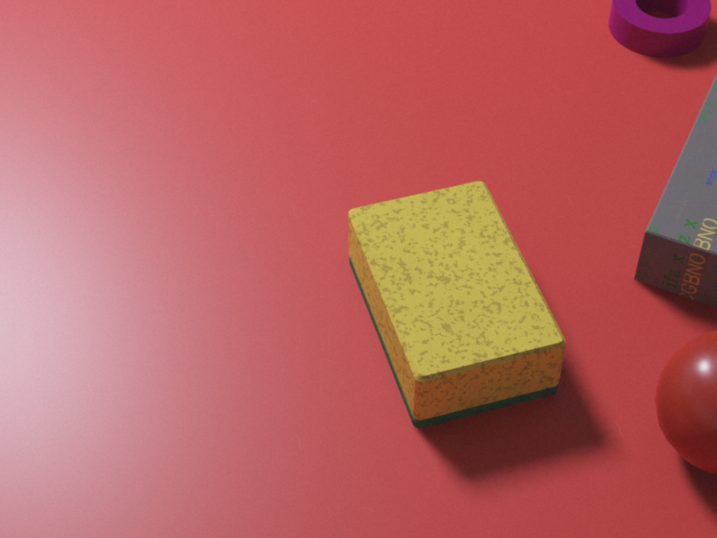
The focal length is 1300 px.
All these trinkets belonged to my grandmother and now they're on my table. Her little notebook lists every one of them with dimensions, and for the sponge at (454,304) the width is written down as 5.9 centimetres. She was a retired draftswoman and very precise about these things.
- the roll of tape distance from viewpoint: 57.4 centimetres
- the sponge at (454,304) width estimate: 5.9 centimetres
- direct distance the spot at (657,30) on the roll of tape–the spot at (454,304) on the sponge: 19.7 centimetres
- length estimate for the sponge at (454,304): 8.7 centimetres
